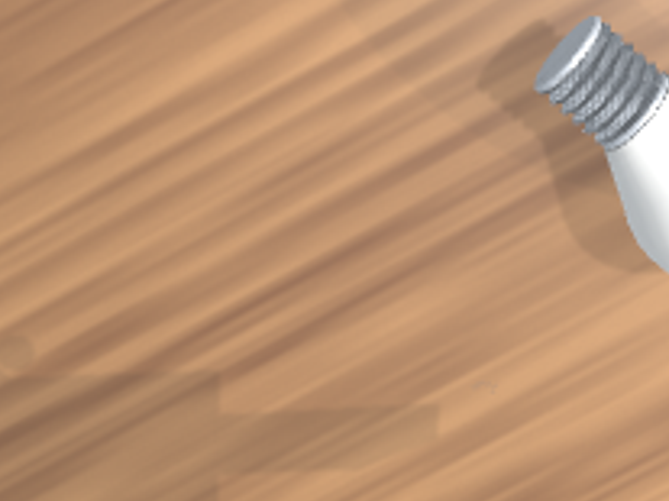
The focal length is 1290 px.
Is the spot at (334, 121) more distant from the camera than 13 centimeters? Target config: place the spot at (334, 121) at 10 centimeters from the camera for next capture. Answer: yes
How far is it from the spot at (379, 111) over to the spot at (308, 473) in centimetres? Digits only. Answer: 6.2
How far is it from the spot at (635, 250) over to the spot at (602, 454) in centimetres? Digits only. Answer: 3.6
